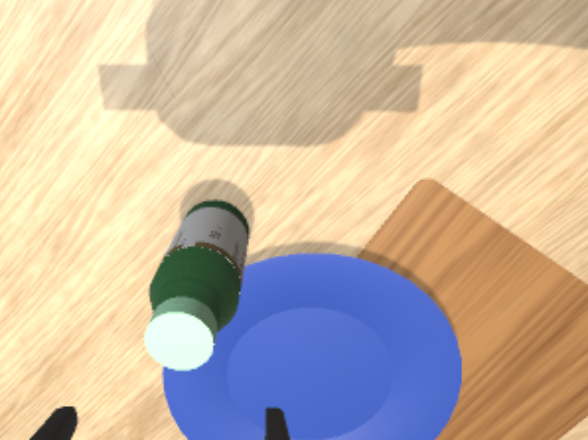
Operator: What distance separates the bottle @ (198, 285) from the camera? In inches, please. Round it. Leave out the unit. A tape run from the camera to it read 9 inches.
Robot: 9
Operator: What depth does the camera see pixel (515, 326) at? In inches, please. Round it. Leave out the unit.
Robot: 14
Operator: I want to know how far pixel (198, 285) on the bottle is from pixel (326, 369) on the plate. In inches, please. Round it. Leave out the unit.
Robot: 7
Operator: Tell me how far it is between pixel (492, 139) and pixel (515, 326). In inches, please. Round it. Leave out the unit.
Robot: 6
